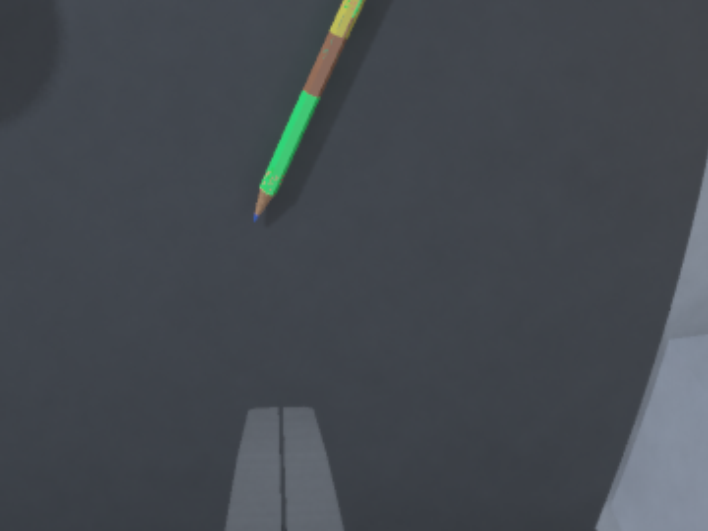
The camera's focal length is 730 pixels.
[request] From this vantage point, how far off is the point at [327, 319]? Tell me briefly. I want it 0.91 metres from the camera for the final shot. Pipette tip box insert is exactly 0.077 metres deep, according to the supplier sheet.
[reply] 0.405 metres.
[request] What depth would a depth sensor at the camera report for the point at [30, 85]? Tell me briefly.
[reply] Roughly 0.312 metres from the viewpoint.
